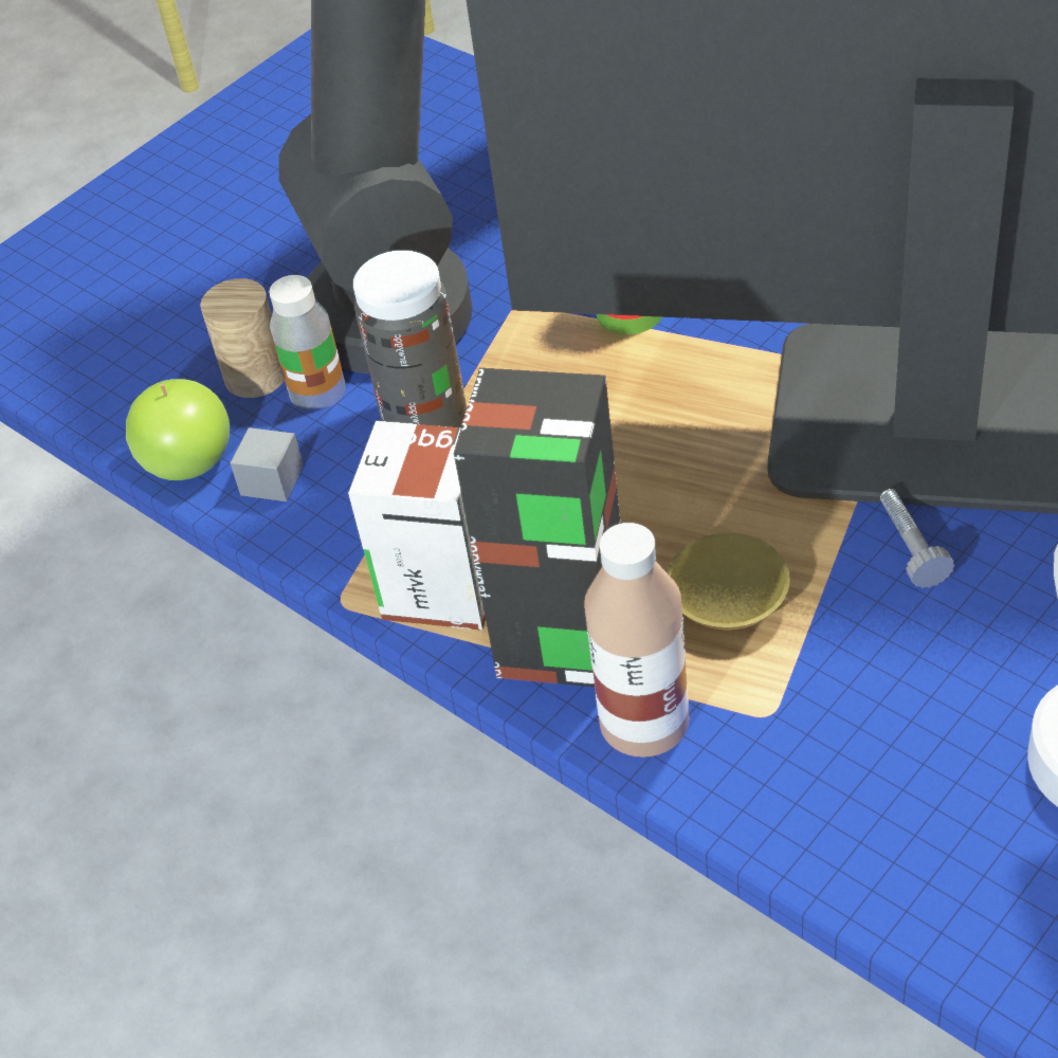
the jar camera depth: 119 cm
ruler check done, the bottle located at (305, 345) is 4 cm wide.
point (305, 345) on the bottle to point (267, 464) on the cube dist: 9 cm
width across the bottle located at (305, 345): 4 cm
